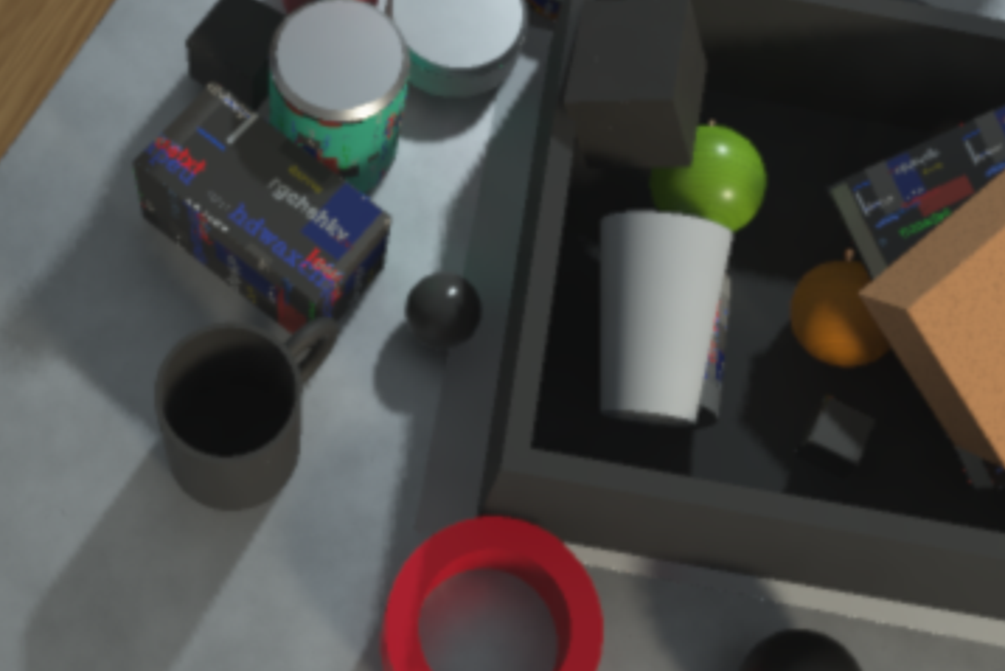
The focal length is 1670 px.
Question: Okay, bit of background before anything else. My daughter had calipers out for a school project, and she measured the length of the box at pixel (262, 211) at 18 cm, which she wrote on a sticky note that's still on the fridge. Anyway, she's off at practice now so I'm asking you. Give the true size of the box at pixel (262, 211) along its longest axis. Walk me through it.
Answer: Real size ~ 18.0 cm (your figure)
So the length is 18.0 cm.
